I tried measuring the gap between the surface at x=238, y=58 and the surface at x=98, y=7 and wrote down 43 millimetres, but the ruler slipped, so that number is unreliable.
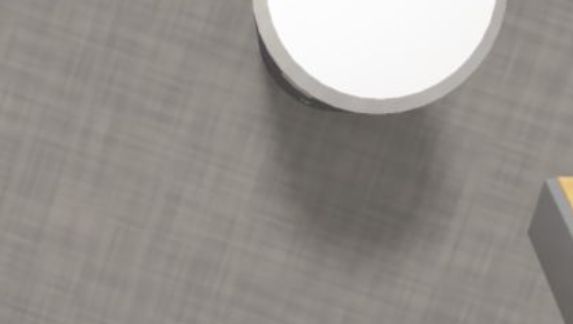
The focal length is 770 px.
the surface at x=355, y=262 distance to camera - 325 millimetres
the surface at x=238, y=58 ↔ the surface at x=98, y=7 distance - 62 millimetres
